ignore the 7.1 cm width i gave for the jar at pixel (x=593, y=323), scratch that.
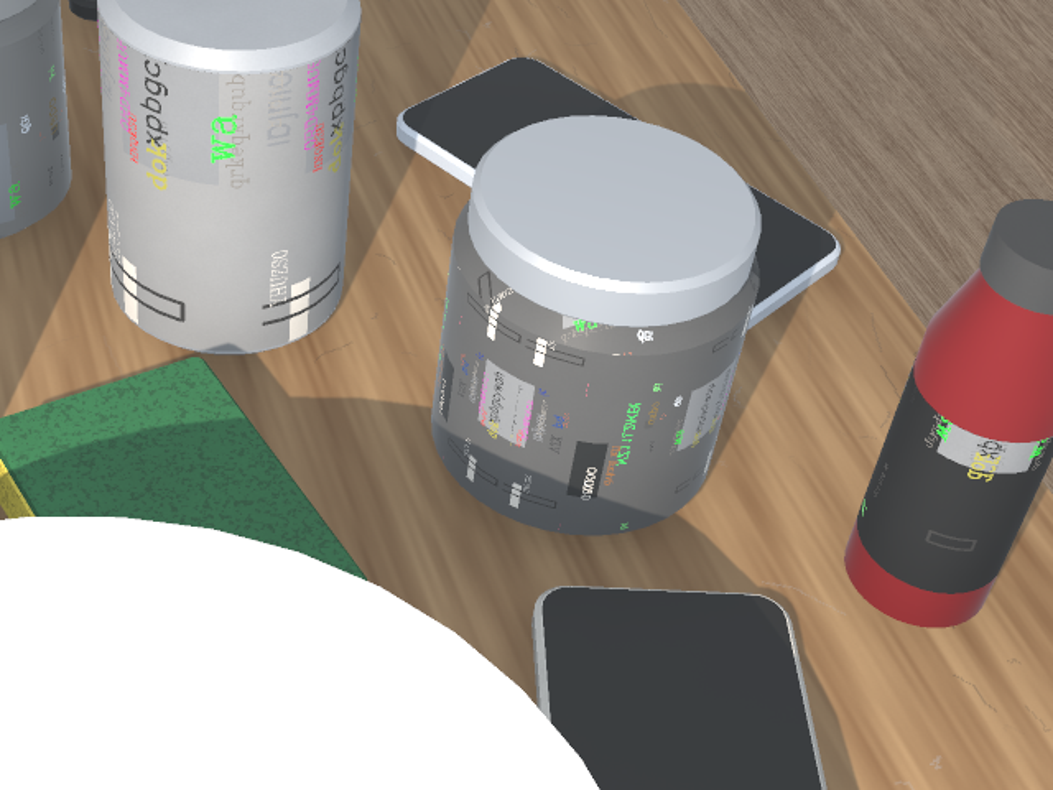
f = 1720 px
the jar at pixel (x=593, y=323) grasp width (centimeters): 8.2
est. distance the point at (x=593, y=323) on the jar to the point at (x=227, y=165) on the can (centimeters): 11.8
